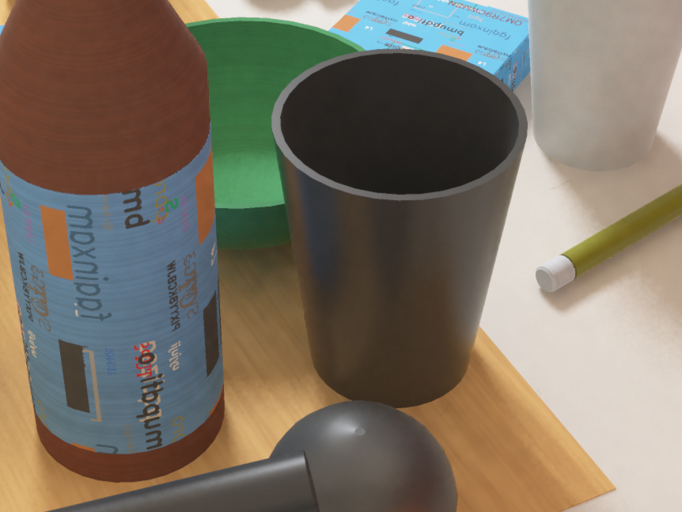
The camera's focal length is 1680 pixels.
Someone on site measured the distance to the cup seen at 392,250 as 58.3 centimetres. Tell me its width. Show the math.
Depth: about 58.3 cm (given)
Edge pixels: (284, 198), (497, 252)
Size in the image = sqrt((497 - 284)^2 + (252 - 198)^2) = 220 px
Actual size = depth * size in the image / focal length = 58.3 * 220 / 1680 = 7.6 cm
